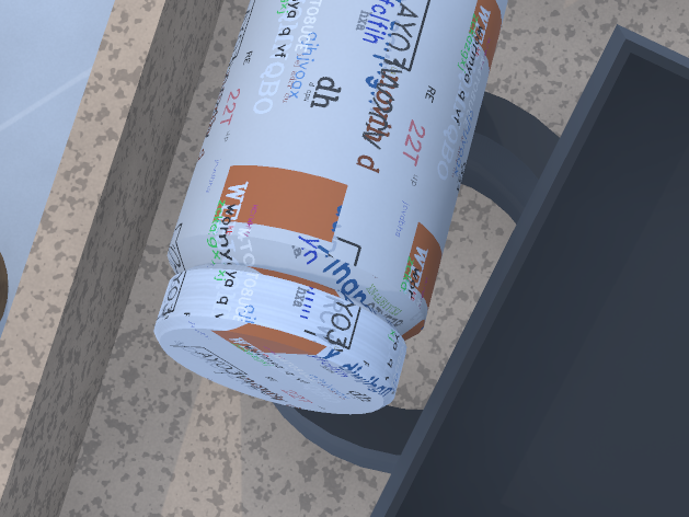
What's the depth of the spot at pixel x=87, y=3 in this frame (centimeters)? About 45.9 centimetres.
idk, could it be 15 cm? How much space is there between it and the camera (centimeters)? About 45.9 centimetres.
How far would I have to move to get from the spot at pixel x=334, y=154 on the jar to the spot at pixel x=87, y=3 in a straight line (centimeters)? About 16.3 centimetres.
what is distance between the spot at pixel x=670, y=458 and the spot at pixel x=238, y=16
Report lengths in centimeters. About 18.7 centimetres.
